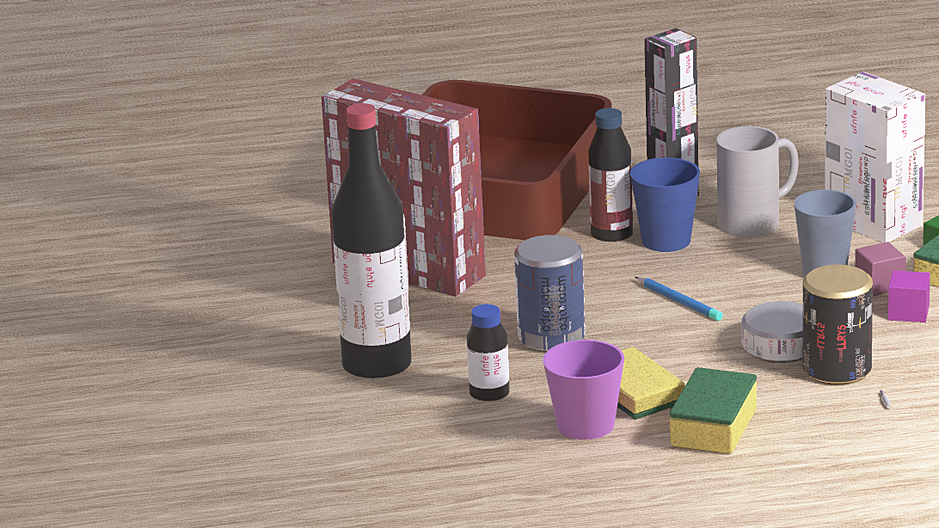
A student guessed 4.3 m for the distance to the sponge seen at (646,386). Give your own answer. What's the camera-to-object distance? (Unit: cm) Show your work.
Actual span ~ 6.3 cm
Endpoints: (621, 374), (669, 408)
Apparent span = sqrt((669 - 621)**2 + (408 - 374)**2) = 59 px
Focal length ~ 3450 px
Distance = focal length * actual span / apparent span = 3450 * 6.3 / 59 = 368.4 cm
